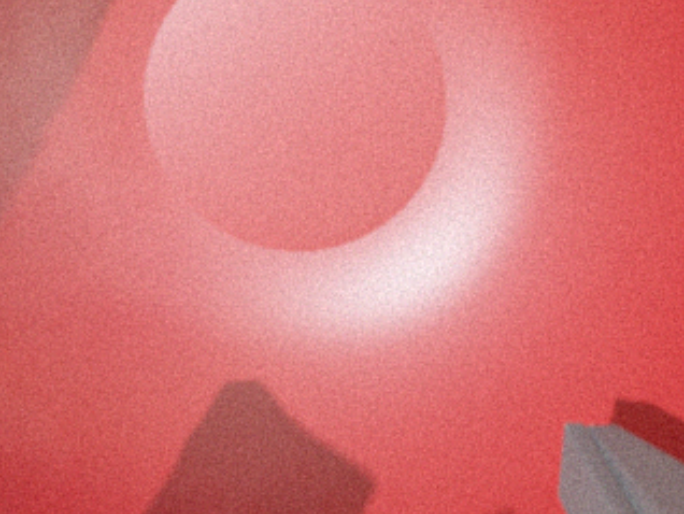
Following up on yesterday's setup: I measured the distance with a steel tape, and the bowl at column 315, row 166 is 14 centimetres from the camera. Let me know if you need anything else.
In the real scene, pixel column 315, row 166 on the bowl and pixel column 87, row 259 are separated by 4.8 centimetres, point to point.
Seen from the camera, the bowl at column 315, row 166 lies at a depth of 14 centimetres.
